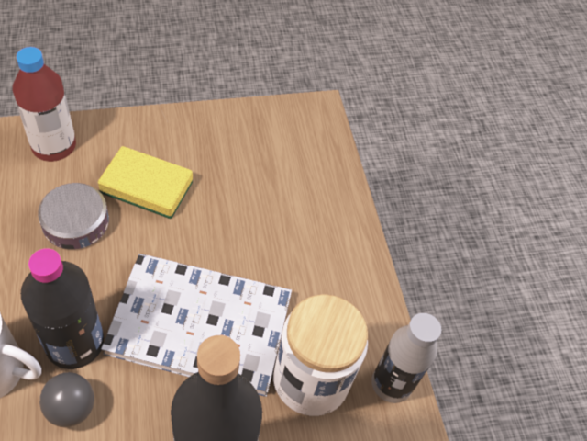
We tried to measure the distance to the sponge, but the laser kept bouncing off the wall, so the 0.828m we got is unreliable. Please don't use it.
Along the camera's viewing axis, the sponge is 0.906m out.
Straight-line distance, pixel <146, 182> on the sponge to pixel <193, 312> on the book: 0.196m.
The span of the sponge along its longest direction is 0.11m.
